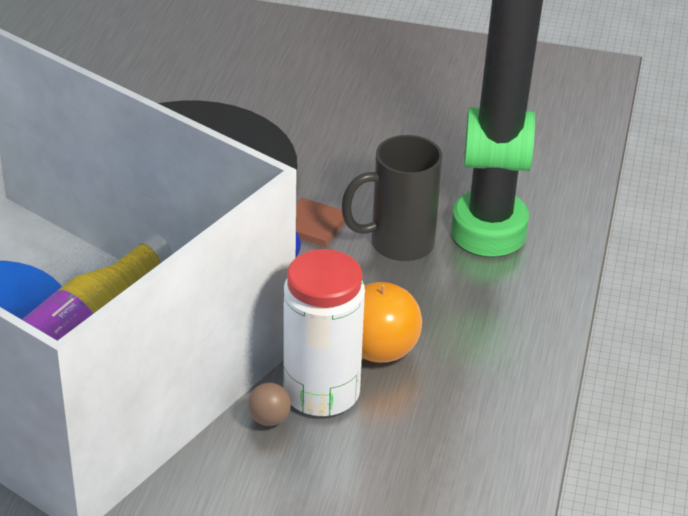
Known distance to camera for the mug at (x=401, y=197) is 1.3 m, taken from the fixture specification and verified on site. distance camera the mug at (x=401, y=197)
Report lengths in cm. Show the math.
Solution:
Depth ≈ 130.0 cm, as given
So the depth is 130.0 cm.
